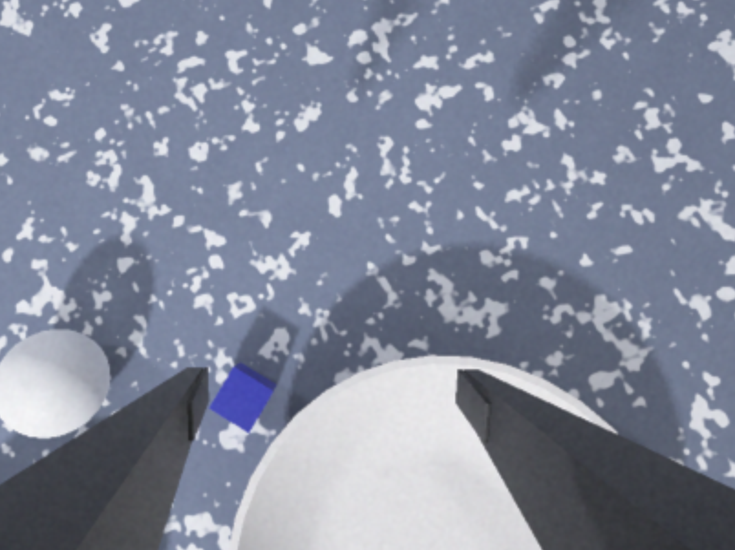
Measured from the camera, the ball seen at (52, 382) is 15.2 cm away.
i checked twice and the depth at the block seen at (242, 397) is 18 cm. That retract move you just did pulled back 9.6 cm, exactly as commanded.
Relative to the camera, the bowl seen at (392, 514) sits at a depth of 19.8 cm.
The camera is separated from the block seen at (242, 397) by 18 cm.
